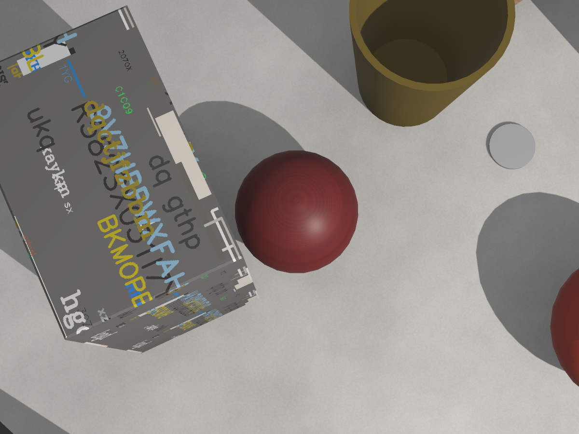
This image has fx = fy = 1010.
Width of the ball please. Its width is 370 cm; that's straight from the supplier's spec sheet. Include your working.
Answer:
370 cm can't be right, so I'll go by the picture.
Depth ≈ 45.5 cm
Edges: (235, 211), (357, 211)
Apparent size = 357 - 235 = 122 px
True size = depth * apparent size / focal length = 45.5 * 122 / 1010 = 5.5 cm
